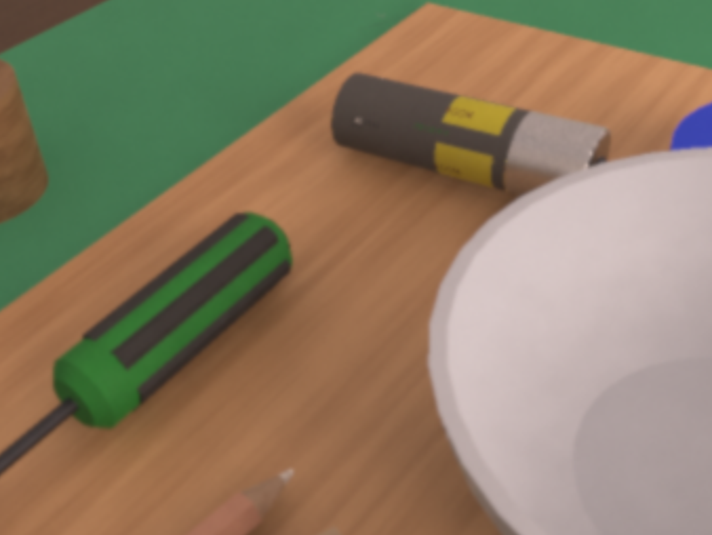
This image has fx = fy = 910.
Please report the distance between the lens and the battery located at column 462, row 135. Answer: about 9.3 in
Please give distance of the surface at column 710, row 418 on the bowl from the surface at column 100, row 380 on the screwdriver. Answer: about 4.7 in
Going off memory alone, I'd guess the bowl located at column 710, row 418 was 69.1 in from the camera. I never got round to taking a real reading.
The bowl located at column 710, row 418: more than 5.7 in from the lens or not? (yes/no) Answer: yes
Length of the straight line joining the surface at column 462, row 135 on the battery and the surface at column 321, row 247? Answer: about 1.8 in
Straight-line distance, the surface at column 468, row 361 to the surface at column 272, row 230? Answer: about 2.5 in
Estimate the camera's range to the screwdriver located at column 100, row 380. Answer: about 6.9 in
